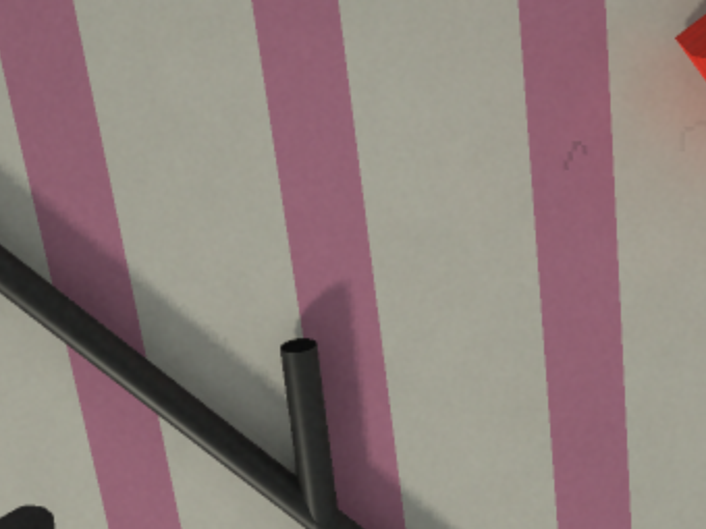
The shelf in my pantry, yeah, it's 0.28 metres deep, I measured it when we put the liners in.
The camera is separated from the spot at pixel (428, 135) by 0.183 metres.
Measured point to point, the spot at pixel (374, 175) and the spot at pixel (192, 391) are 0.049 metres apart.
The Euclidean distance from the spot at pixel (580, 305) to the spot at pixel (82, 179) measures 0.081 metres.
